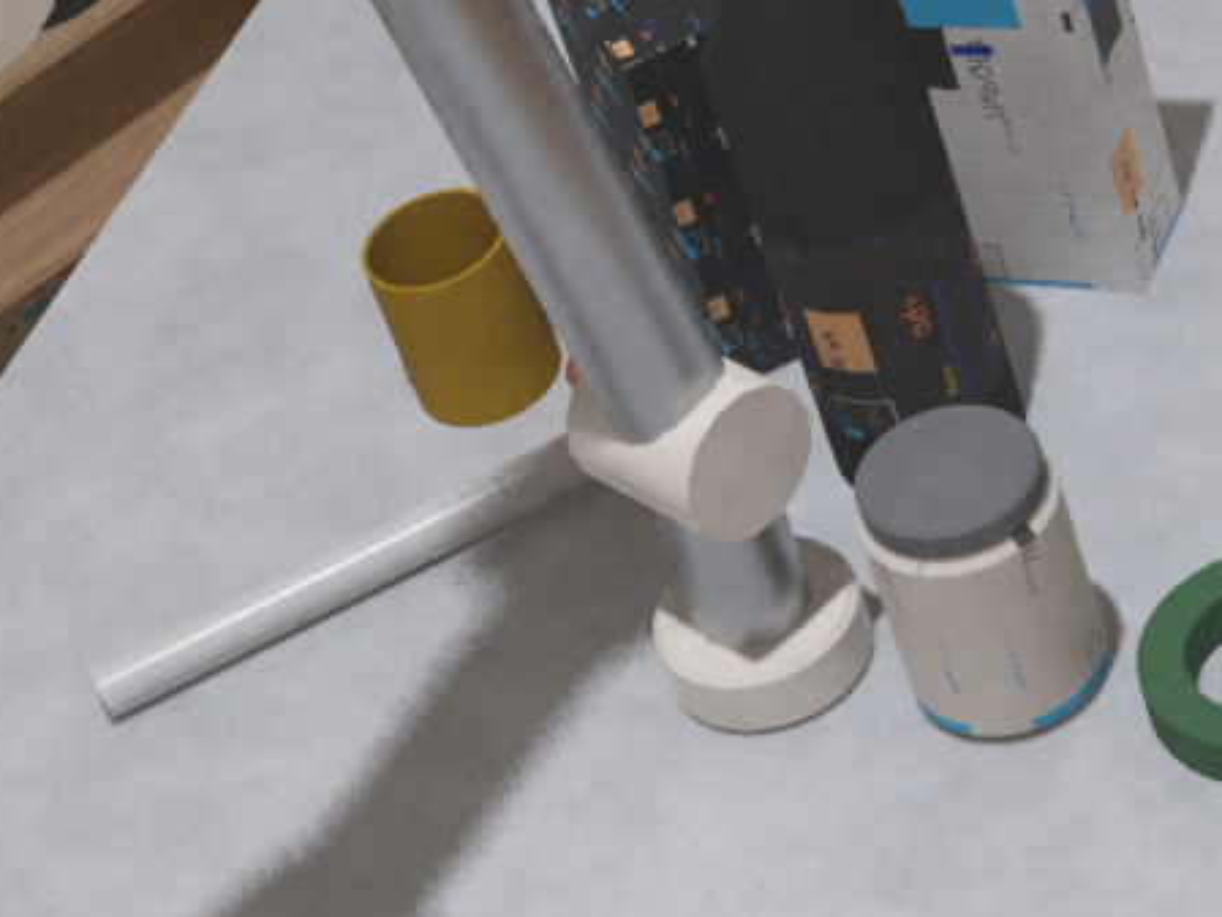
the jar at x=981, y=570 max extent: 0.14 m
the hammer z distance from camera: 1.97 m
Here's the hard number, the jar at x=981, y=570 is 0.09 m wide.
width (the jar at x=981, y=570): 0.09 m
